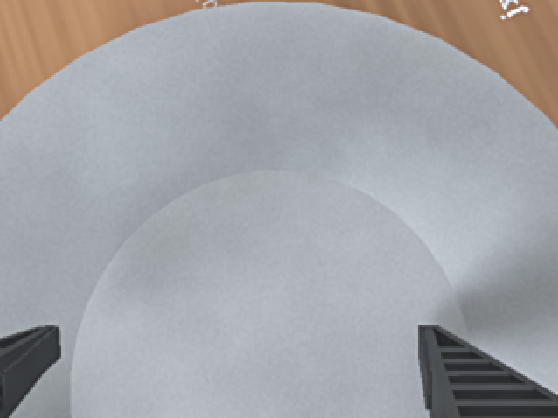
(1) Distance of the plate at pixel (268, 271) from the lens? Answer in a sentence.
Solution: It's roughly 15 cm from the lens.
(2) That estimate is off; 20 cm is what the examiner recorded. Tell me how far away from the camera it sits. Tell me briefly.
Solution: 20 cm from the camera.
